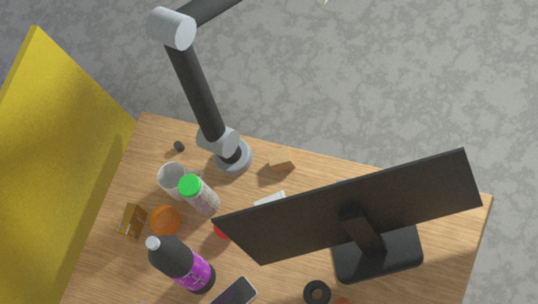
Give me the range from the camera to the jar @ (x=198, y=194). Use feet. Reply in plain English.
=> 8.2 ft from the camera.
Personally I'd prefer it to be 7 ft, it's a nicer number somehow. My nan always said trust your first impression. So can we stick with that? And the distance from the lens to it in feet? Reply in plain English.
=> Looks like 8.2 ft.
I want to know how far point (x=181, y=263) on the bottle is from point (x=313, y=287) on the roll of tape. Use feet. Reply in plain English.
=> Roughly 1.1 ft in a straight line.
